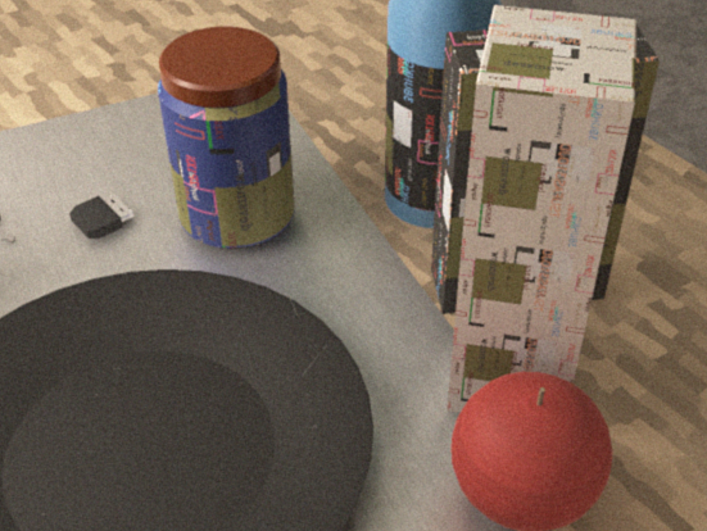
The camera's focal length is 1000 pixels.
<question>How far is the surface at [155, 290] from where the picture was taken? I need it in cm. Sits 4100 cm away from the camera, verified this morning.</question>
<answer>4100 cm can't be right. It looks like about 59.9 cm.</answer>
